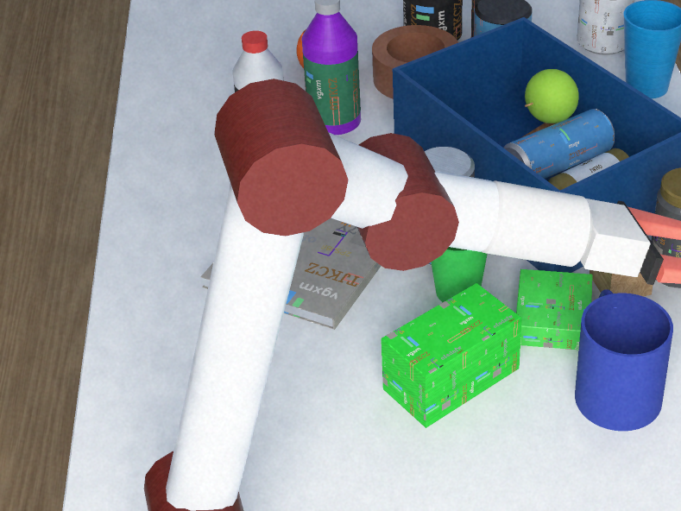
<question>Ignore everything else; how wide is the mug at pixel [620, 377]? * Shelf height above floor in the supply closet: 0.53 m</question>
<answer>about 0.083 m</answer>
